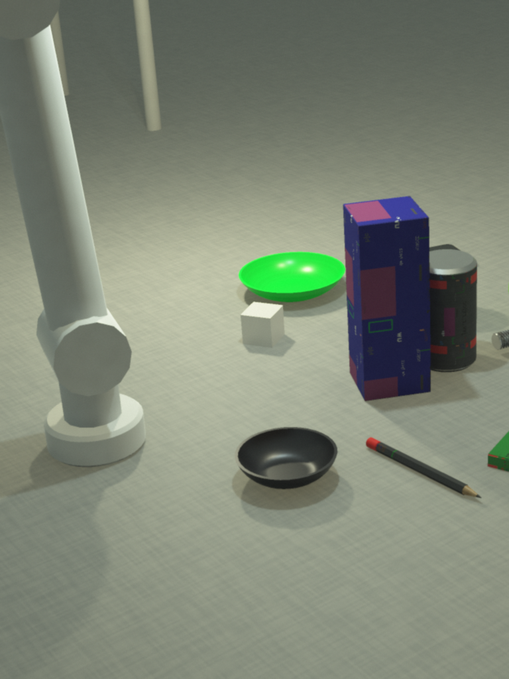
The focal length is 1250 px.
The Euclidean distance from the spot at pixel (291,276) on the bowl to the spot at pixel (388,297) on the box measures 37.1 cm.
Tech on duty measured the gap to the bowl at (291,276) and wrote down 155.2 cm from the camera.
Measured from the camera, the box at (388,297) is 121.3 cm away.
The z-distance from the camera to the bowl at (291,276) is 155.2 cm.
